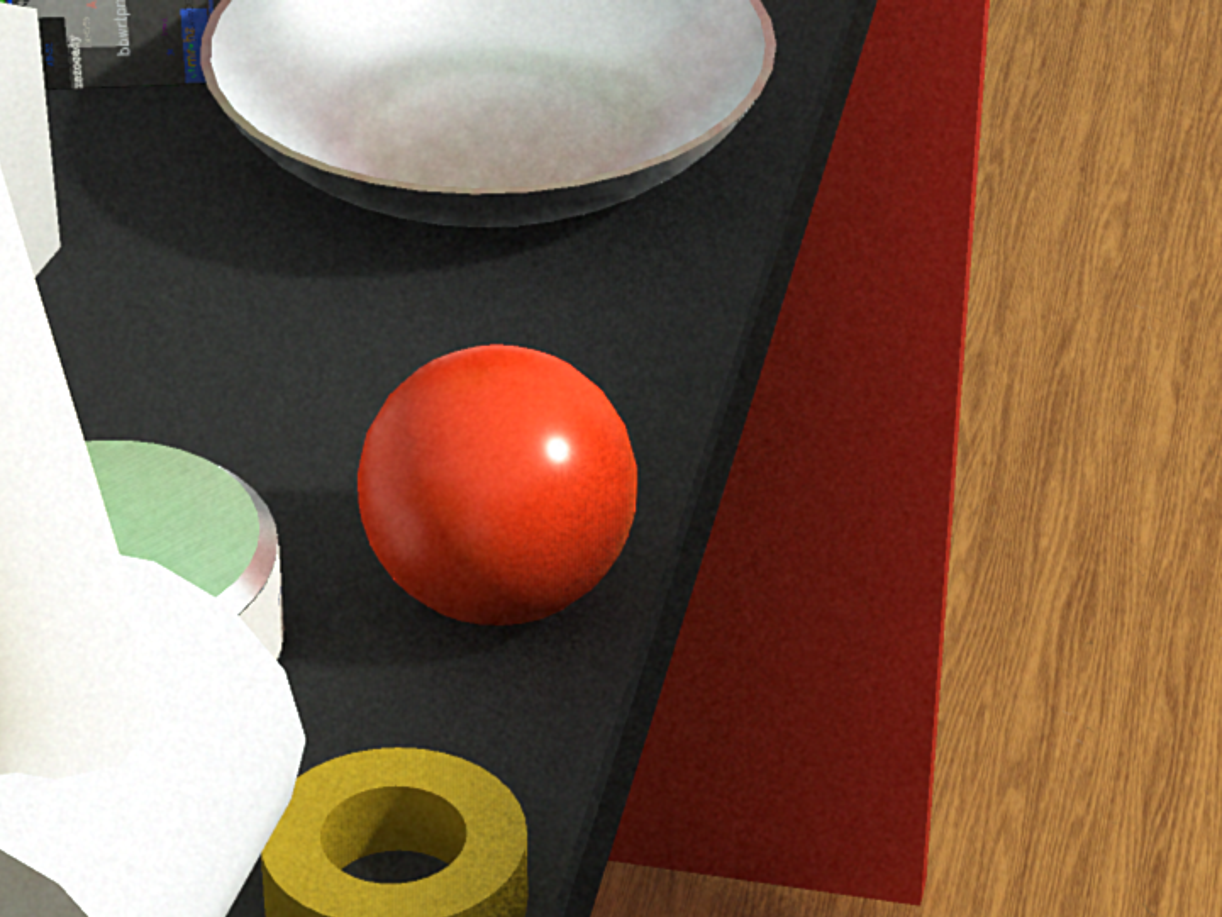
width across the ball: 65mm
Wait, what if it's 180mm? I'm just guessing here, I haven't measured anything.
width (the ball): 65mm
